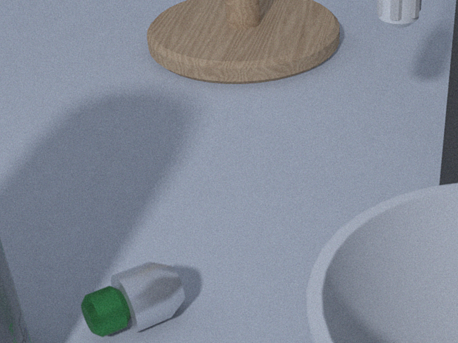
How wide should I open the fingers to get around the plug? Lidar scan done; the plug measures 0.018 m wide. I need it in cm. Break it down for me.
True size: about 1.8 cm (from the question)
Answer: 1.8 cm
